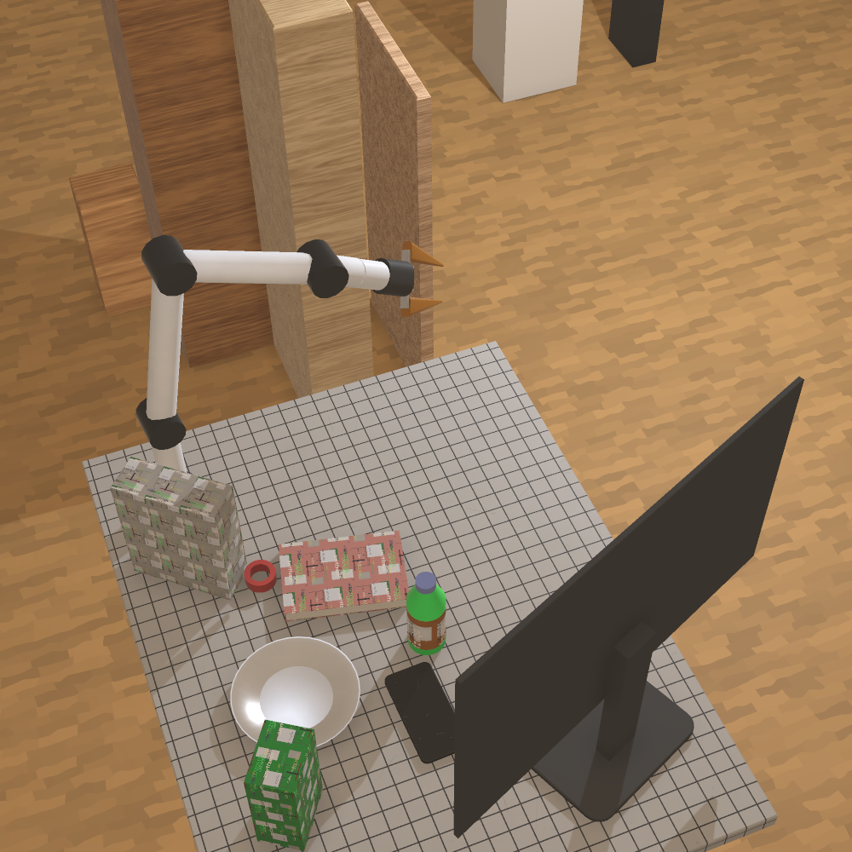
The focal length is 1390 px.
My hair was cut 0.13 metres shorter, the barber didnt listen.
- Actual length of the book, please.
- 0.19 metres.
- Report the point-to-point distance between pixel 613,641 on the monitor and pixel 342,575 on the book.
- 0.54 metres.
